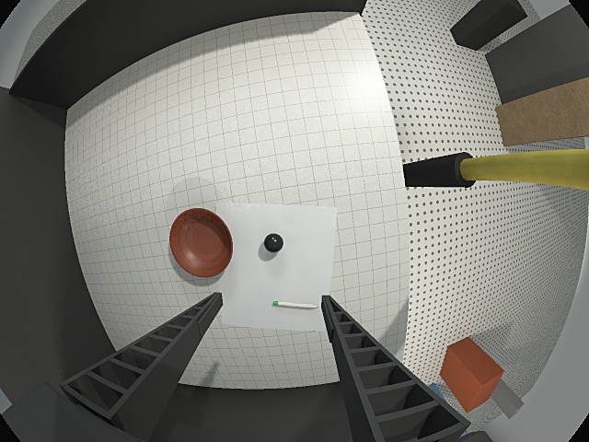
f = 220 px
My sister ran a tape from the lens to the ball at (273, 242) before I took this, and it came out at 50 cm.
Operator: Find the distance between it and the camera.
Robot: The ball at (273, 242) is at a depth of 50 cm.
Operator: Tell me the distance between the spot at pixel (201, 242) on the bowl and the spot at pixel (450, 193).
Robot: Taking depth into account, the spot at pixel (201, 242) on the bowl and the spot at pixel (450, 193) are 153.6 cm apart.
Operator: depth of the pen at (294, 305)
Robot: Along the camera's viewing axis, the pen at (294, 305) is 56 cm out.
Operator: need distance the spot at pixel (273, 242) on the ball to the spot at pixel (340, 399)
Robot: Straight-line distance, the spot at pixel (273, 242) on the ball to the spot at pixel (340, 399): 62.2 cm.
